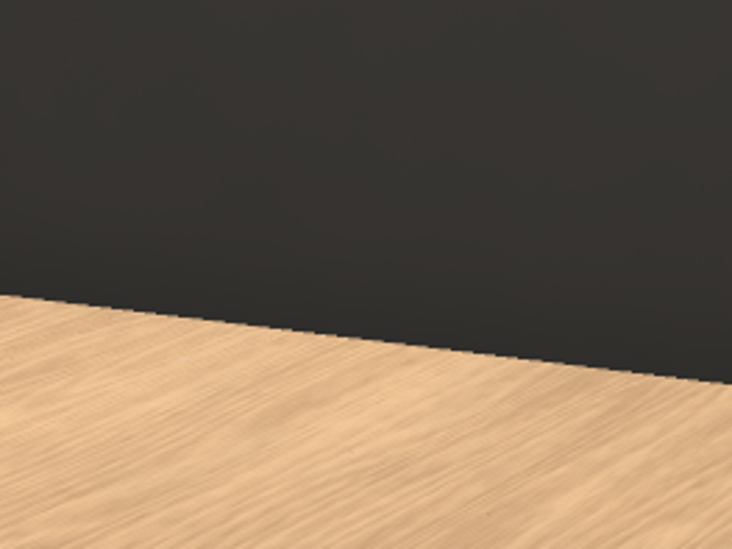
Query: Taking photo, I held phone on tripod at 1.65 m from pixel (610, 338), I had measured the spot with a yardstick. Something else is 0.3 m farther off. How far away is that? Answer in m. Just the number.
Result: 1.95
